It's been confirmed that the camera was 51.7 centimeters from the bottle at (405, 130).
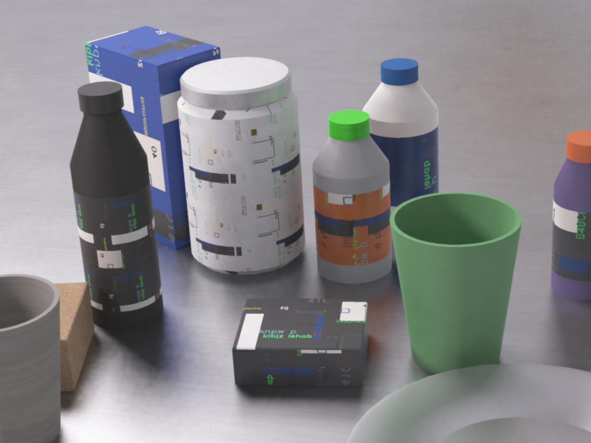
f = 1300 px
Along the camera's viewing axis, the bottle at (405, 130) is 51.7 centimeters out.
